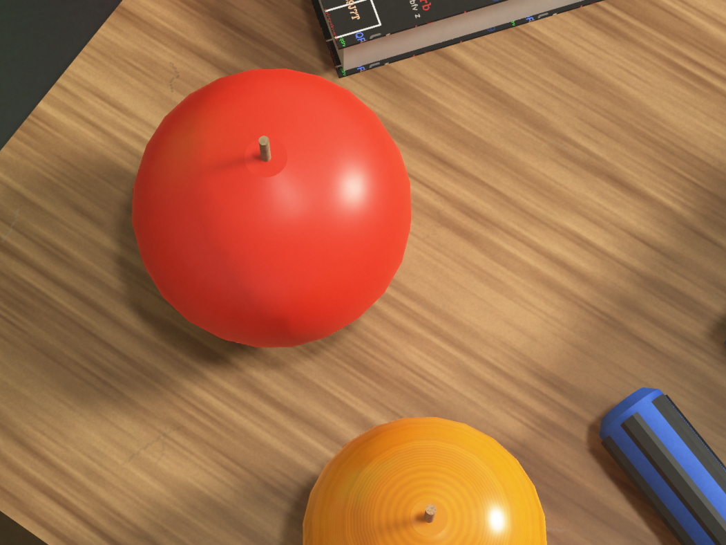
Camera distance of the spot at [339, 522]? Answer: 38.5 cm
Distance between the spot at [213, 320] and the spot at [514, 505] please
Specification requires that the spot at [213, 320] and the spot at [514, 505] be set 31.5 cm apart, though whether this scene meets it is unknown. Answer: 9 cm
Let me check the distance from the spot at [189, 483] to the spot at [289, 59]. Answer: 13.2 cm
